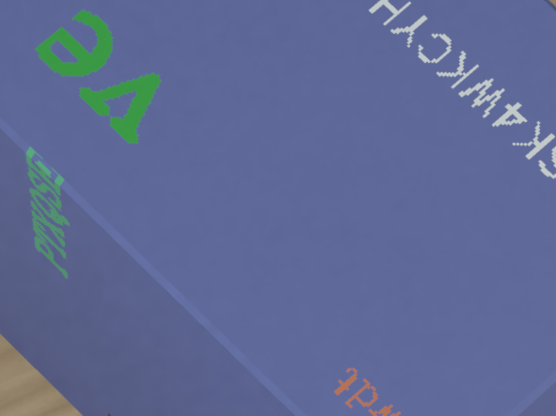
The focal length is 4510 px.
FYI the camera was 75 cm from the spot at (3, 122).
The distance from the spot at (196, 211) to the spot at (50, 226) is 3.5 cm.
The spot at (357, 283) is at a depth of 73.8 cm.
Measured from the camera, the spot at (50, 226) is 76.7 cm away.
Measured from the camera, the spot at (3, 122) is 75 cm away.
